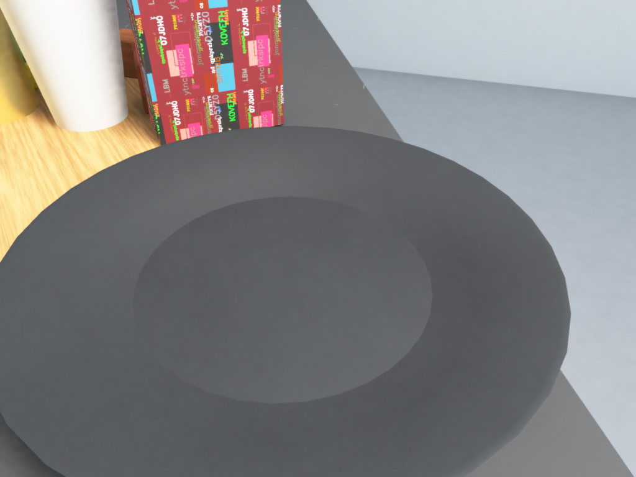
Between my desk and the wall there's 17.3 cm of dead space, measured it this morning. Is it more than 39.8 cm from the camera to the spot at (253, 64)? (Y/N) N
